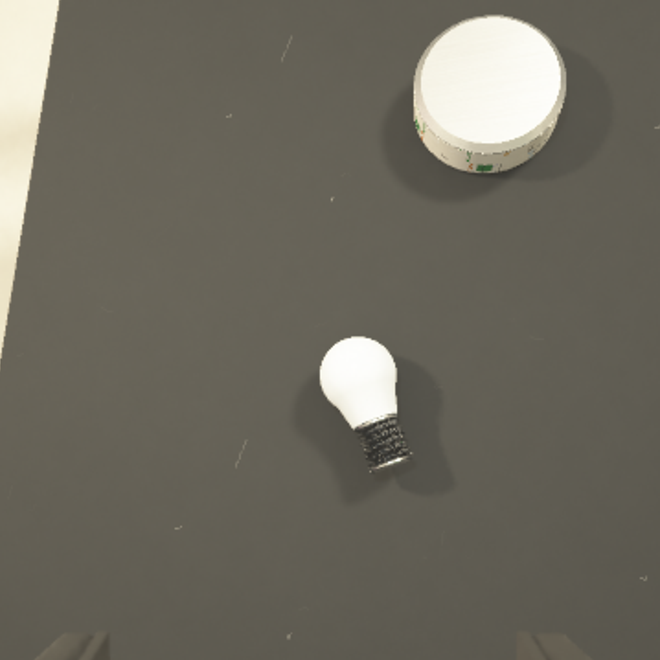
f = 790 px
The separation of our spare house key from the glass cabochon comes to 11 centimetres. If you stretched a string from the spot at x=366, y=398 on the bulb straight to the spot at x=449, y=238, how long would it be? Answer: 11.7 centimetres
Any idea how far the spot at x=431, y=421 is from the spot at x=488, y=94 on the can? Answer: 18.7 centimetres
